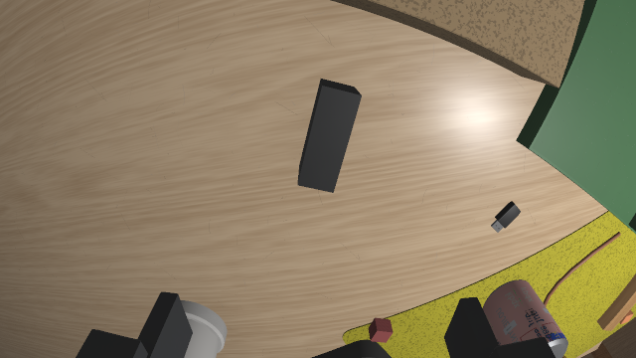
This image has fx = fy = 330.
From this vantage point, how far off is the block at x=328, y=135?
8.9 inches
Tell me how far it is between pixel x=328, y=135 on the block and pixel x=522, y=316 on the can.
11.6 inches
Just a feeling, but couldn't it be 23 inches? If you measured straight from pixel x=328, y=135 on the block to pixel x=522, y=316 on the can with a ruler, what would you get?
11.6 inches
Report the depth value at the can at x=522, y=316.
11.5 inches
